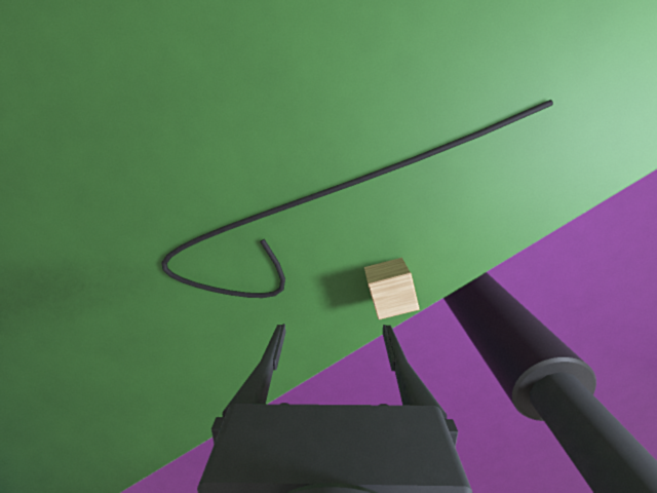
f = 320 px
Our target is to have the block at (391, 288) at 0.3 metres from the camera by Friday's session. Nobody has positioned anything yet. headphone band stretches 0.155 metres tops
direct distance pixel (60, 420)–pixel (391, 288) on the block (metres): 0.45
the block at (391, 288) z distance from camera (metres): 0.284
